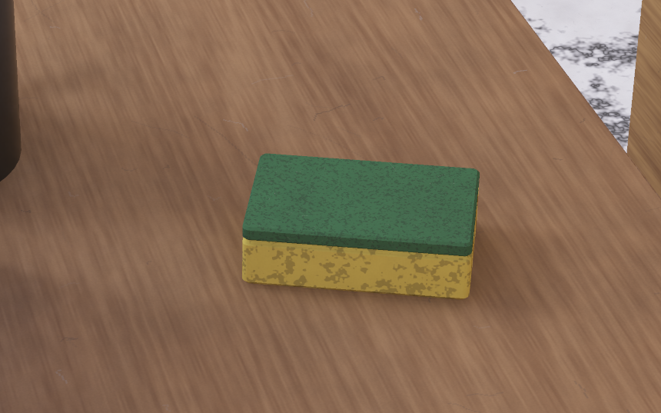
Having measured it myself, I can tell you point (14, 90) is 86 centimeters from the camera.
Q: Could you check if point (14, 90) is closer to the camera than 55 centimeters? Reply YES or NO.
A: NO
